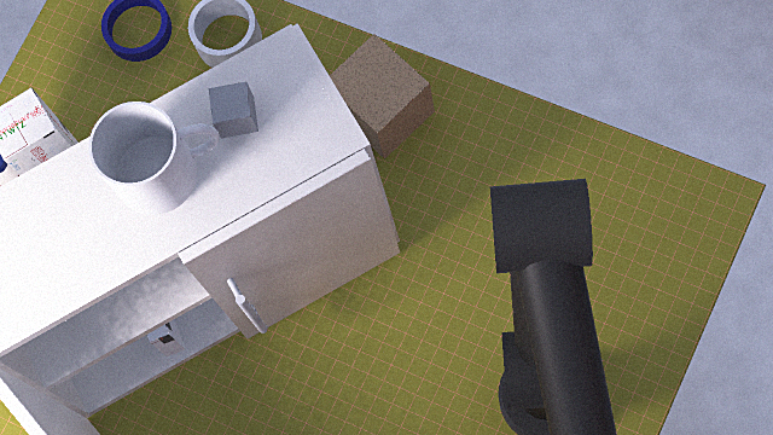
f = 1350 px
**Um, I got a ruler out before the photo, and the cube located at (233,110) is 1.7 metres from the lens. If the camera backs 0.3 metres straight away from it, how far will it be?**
2 metres

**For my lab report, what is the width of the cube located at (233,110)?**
0.05 metres

